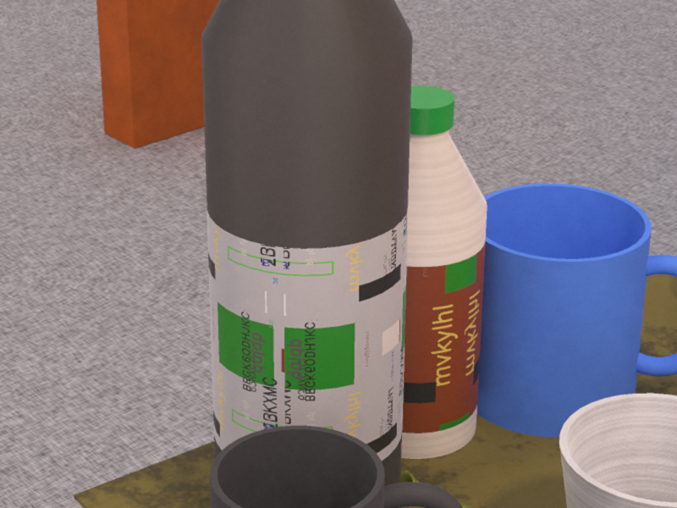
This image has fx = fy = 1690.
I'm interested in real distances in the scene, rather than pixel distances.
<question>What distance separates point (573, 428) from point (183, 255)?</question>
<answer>About 224.9 cm.</answer>
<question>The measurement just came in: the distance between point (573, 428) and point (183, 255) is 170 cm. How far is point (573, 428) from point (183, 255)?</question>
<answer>170 cm.</answer>
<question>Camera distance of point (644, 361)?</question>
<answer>About 66.1 cm.</answer>
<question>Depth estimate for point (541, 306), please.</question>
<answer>About 62.6 cm.</answer>
